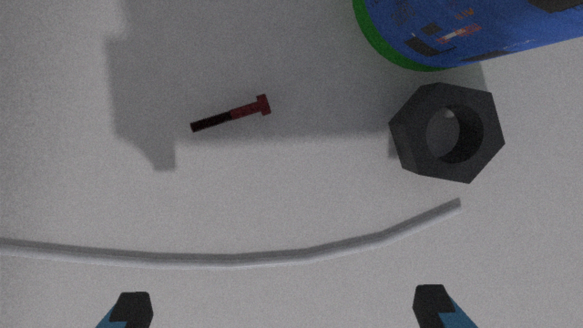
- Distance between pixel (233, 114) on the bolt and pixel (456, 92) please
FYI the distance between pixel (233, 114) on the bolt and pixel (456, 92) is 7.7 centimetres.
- That's given as 7.7 centimetres.
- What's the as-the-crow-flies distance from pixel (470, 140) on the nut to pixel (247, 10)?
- Straight line: 9.4 centimetres.
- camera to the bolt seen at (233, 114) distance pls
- That's 13.9 centimetres.
